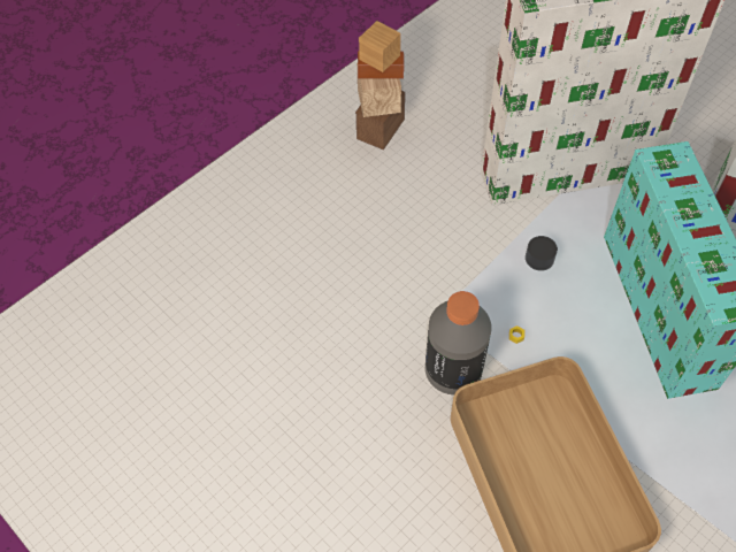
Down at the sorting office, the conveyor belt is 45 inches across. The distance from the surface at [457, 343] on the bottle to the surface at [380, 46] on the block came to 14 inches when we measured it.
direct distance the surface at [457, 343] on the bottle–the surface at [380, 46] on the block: 14 inches.
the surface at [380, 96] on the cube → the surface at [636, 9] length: 13 inches.
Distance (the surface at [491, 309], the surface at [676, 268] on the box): 8 inches.
